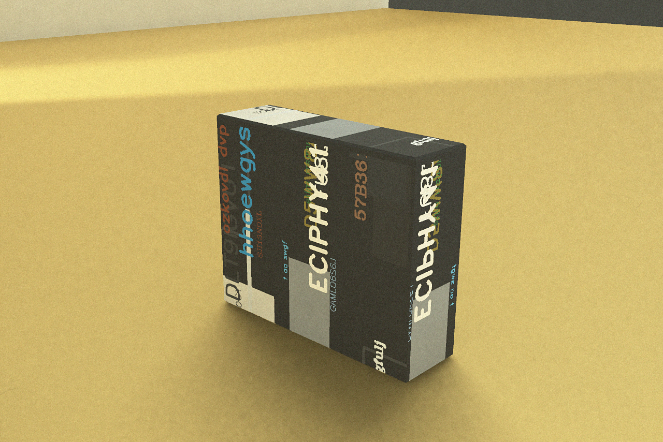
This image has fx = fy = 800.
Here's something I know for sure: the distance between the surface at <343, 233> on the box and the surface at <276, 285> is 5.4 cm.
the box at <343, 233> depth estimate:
32.5 cm
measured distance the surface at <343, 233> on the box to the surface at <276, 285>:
5.4 cm
